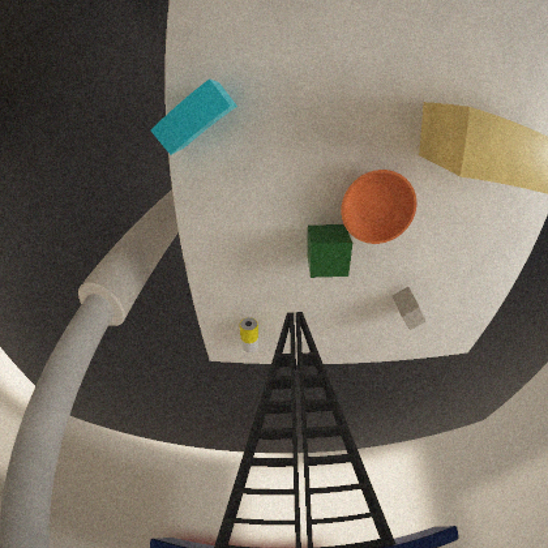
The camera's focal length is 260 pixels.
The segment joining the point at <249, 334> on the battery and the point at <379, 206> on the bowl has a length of 233 millimeters.
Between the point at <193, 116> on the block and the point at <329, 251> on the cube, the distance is 177 millimeters.
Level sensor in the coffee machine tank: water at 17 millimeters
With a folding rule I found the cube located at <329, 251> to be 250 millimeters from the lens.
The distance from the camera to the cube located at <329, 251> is 250 millimeters.
